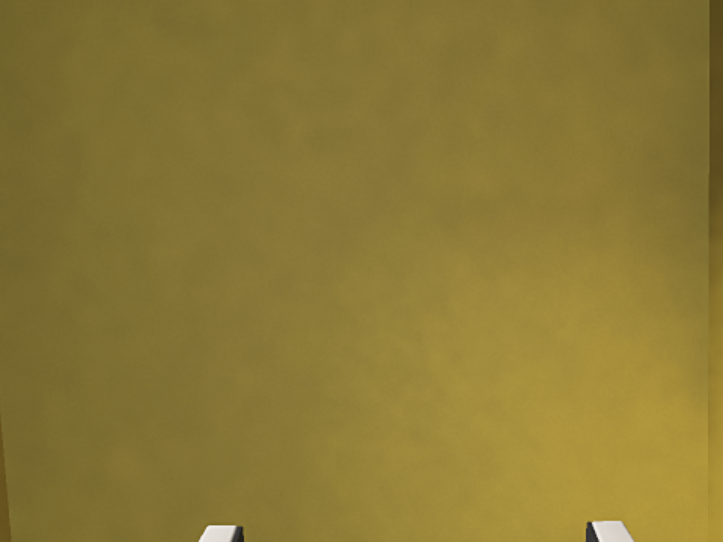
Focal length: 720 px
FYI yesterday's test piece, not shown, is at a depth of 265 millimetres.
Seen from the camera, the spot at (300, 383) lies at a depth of 188 millimetres.
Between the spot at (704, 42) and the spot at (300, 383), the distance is 131 millimetres.
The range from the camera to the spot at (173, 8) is 182 millimetres.
